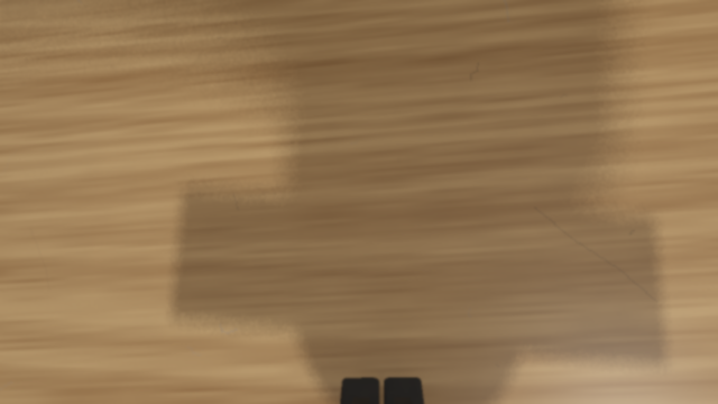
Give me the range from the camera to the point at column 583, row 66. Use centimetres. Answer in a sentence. The distance between the lens and the point at column 583, row 66 is 15.4 cm.
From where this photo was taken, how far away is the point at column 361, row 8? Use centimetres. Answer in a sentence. The distance between the lens and the point at column 361, row 8 is 16.8 cm.
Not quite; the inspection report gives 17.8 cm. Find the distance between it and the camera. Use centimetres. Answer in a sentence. The distance from the camera to the point at column 361, row 8 is 17.8 cm.
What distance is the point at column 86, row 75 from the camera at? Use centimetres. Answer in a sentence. The scene depth at the point at column 86, row 75 is 18.5 cm.
